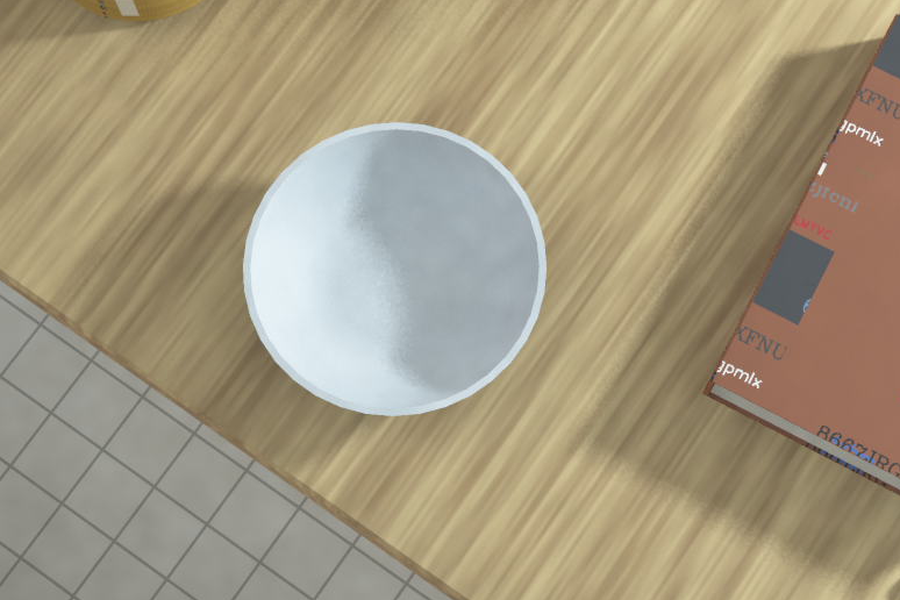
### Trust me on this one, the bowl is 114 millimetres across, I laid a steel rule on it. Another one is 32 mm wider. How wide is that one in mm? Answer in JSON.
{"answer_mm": 146}

